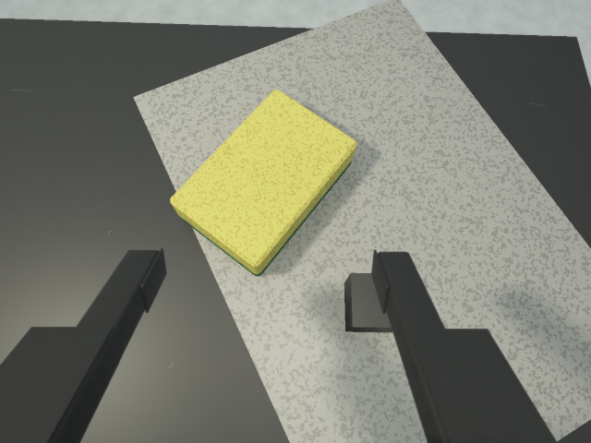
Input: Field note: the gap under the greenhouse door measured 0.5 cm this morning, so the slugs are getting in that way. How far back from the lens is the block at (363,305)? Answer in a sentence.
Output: Relative to the camera, the block at (363,305) sits at a depth of 23.5 cm.
